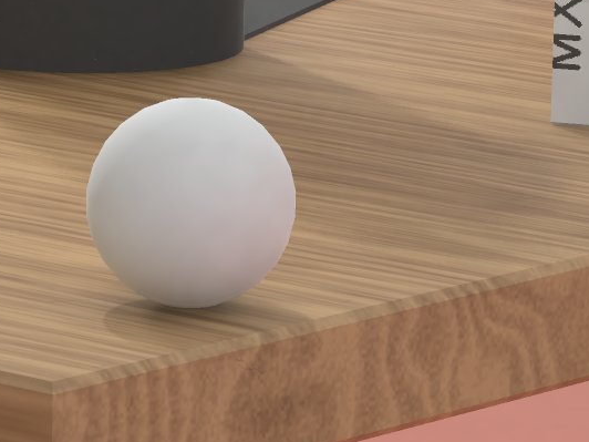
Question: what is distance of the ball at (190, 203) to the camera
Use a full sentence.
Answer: The distance between the lens and the ball at (190, 203) is 1.23 meters.

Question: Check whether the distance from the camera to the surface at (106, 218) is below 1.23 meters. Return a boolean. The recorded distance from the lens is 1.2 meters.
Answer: true

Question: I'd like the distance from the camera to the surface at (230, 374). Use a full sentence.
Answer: The range from the camera to the surface at (230, 374) is 1.19 meters.

